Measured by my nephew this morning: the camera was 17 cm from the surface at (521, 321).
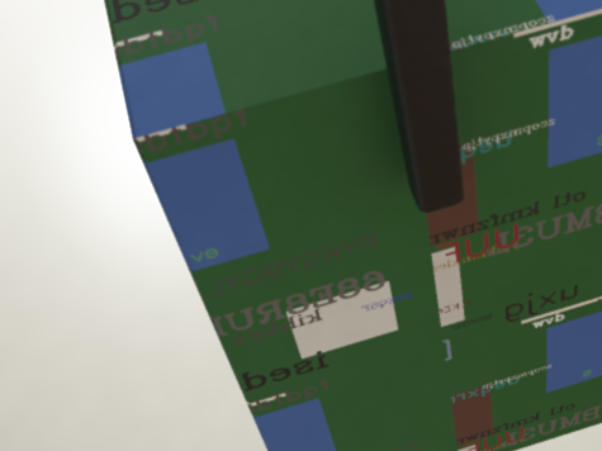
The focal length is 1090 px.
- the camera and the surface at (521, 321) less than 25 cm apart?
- Yes
